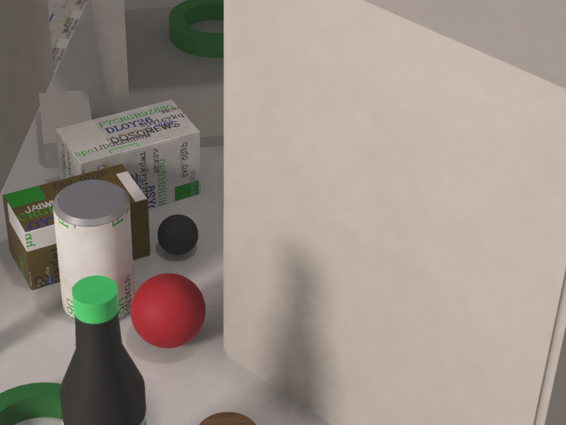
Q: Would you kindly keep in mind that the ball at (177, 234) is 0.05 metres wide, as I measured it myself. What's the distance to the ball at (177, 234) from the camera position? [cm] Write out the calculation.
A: Actual span = 5.0 cm (as stated)
Edges: (157, 234), (198, 234)
Apparent span = 198 - 157 = 41 px
Focal length ~ 1260 px
Distance from the camera = focal length * actual span / apparent span = 1260 * 5.0 / 41 = 153.7 cm
